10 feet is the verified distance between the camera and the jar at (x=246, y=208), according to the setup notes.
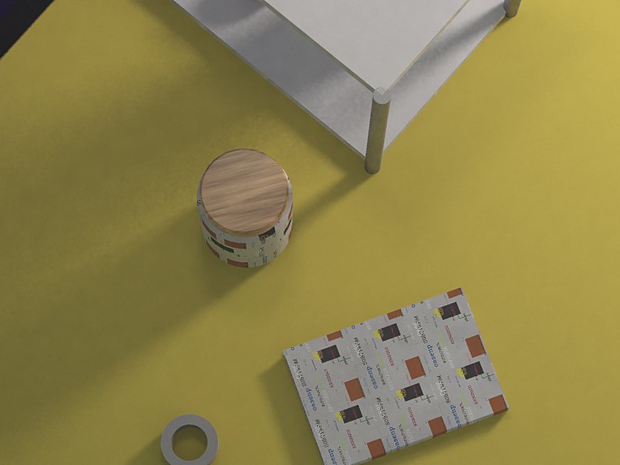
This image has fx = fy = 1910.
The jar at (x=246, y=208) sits 10 feet from the camera.
